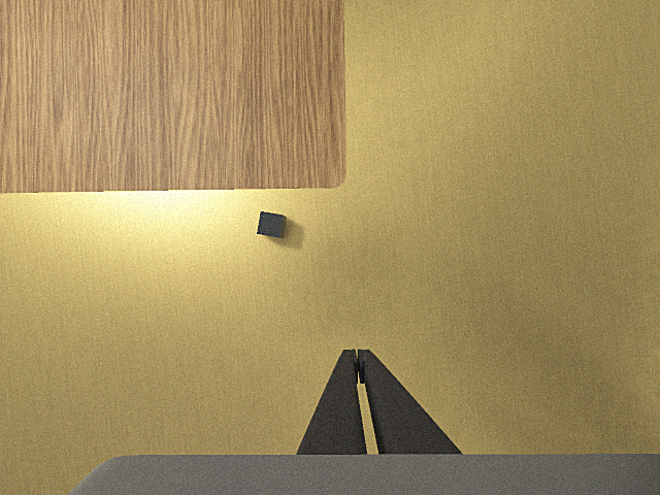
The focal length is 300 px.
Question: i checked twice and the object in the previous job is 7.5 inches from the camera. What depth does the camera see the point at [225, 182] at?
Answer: approx. 10 inches

